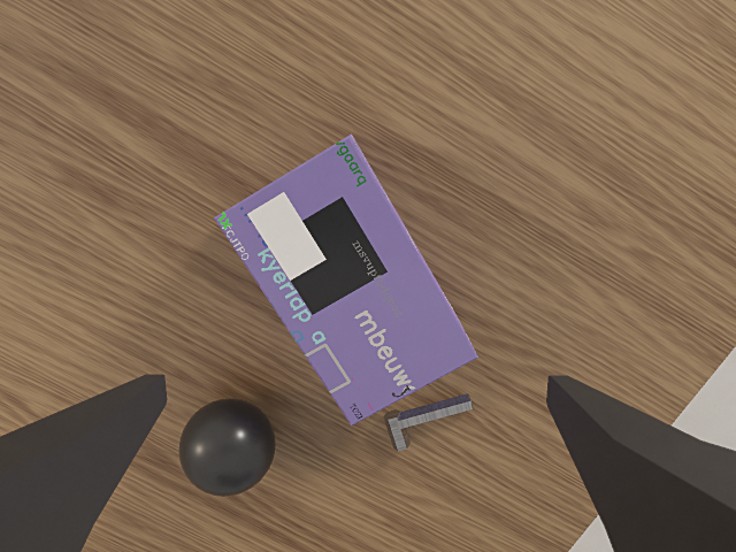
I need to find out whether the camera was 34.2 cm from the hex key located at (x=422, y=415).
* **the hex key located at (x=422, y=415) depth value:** 25.5 cm
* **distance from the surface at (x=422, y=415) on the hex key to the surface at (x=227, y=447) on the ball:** 8.5 cm
